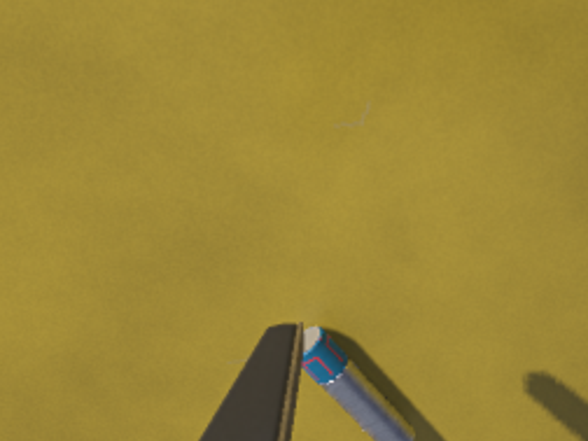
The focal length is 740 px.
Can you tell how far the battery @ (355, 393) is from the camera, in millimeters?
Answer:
189
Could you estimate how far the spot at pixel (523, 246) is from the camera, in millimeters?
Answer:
173
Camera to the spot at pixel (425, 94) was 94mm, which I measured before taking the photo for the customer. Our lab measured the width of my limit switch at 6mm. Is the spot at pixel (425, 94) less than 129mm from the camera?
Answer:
yes
